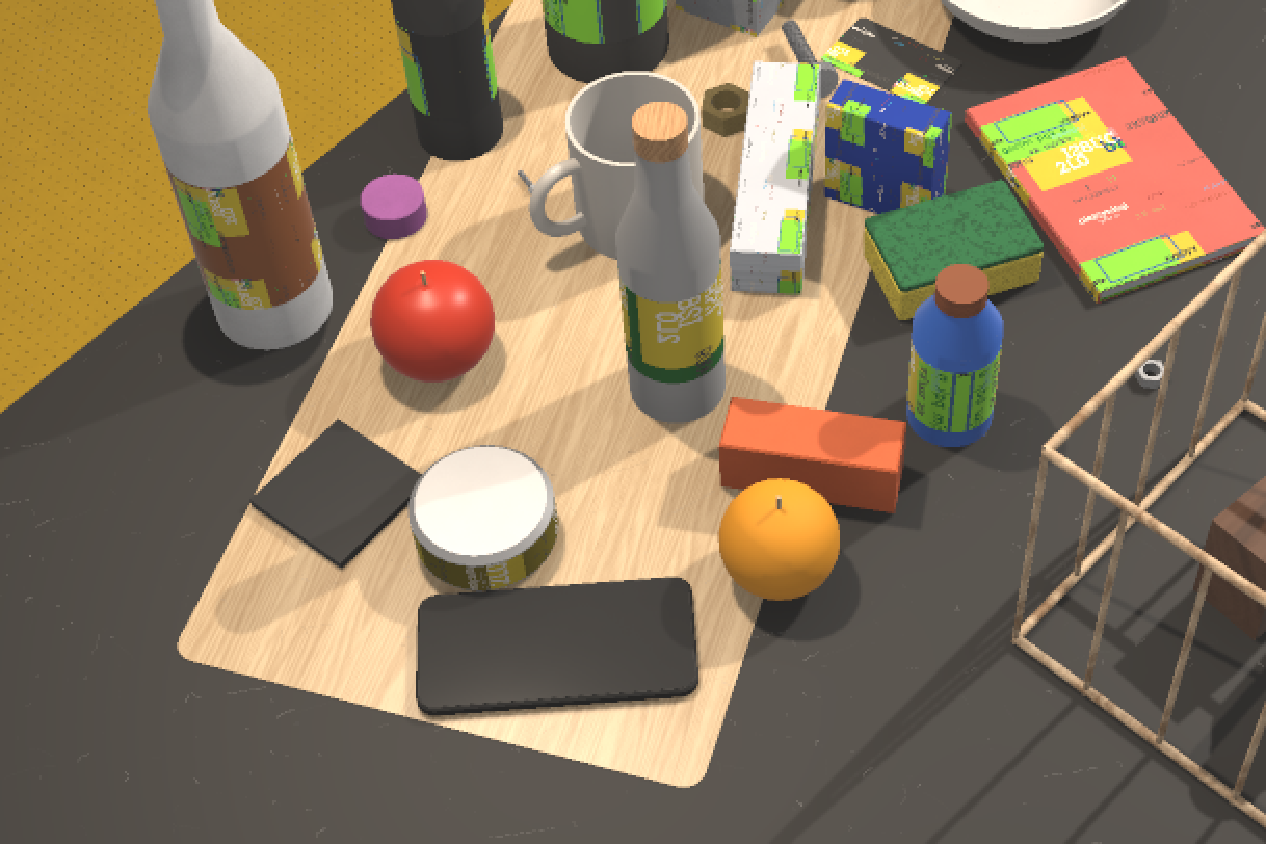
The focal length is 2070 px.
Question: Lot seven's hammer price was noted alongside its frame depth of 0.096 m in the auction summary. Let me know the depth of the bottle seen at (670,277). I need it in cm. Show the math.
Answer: True size ≈ 5.8 cm
Opposite edges: (617, 267), (719, 258)
Size in the image = √((719 - 617)² + (267 - 258)²) = 102 px
Depth = focal length × true size / size in the image = 2070 × 5.8 / 102 = 117.7 cm
